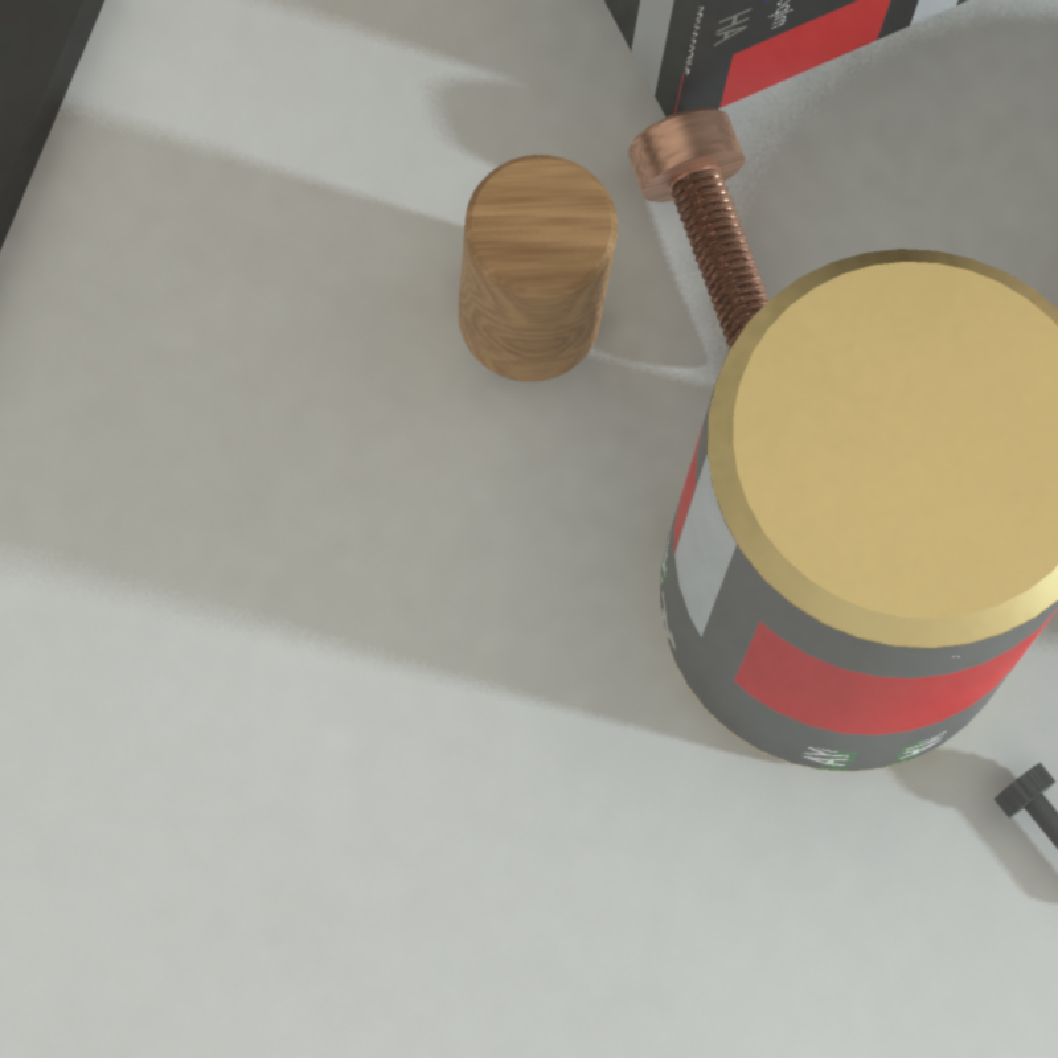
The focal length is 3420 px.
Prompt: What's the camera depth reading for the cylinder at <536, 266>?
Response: 0.67 meters

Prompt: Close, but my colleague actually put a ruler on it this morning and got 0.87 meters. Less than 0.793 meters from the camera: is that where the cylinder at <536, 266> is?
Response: No

